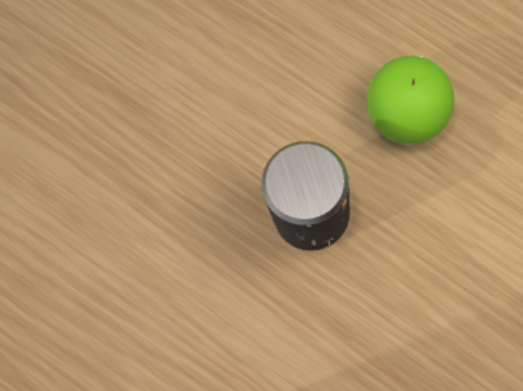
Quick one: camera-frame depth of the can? It's roughly 70.9 centimetres from the lens.
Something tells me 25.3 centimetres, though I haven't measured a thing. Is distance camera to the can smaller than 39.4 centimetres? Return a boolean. False
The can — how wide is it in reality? Close to 7.1 centimetres.
